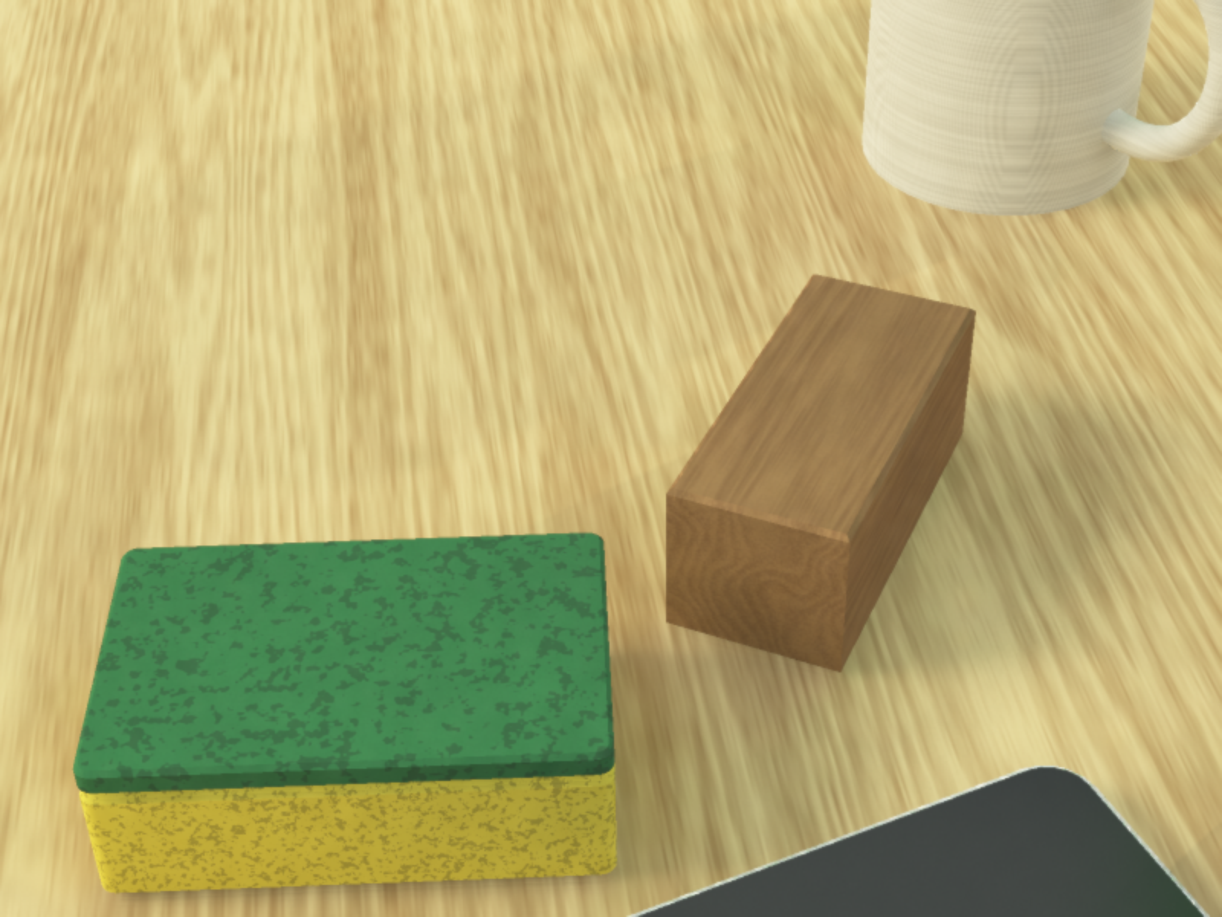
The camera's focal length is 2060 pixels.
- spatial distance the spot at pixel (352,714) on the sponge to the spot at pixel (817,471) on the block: 11.3 centimetres
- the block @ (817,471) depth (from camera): 43.3 centimetres
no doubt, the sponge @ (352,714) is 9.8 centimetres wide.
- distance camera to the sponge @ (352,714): 38.3 centimetres
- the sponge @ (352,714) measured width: 9.8 centimetres
